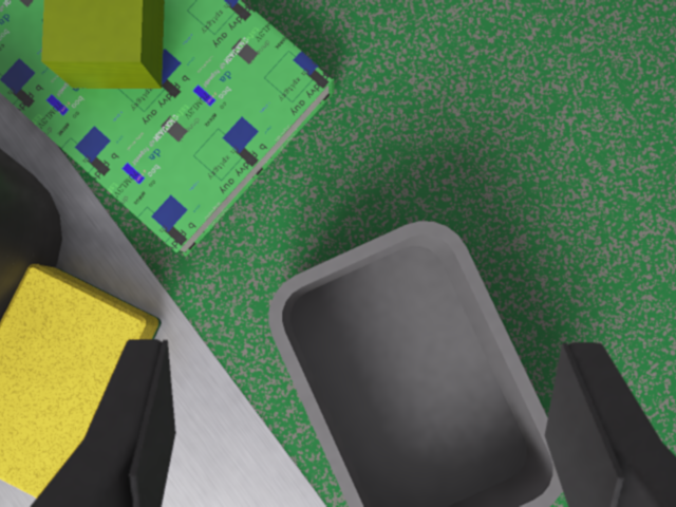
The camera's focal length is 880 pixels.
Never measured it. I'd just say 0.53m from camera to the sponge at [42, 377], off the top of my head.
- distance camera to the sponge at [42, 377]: 0.429m
